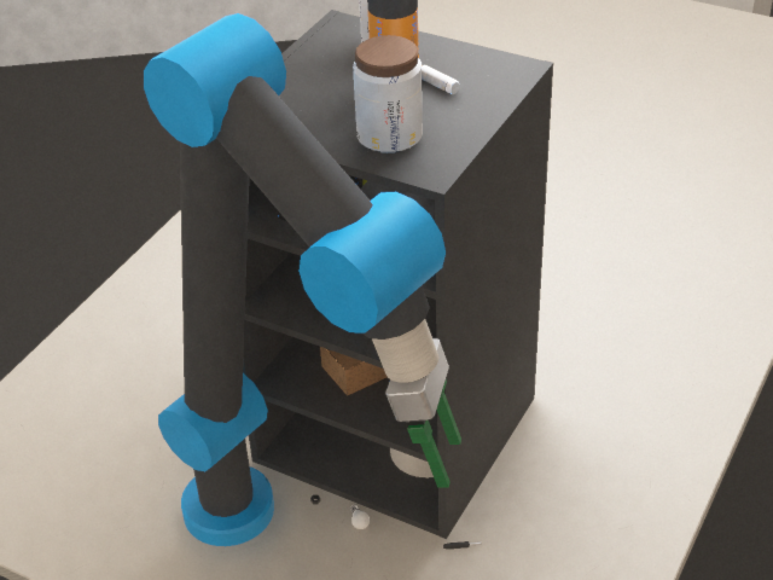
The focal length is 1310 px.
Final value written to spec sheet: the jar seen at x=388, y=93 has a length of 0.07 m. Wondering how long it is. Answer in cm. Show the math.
Real size = 7.0 cm (your figure)
Answer: 7.0 cm
